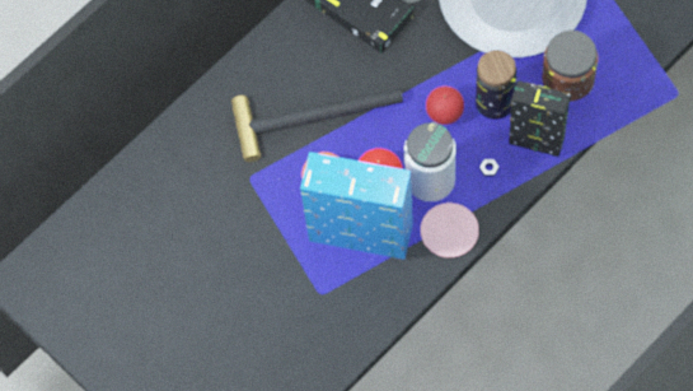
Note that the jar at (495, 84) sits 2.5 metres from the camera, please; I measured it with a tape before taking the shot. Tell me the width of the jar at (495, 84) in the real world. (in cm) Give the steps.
Depth = 250.0 cm (given)
Opposite edges: (476, 84), (515, 84)
Size in pixels = 515 - 476 = 39 px
Focal length ≈ 2080 px
Real size = depth × size in pixels / focal length = 250.0 × 39 / 2080 = 4.7 cm
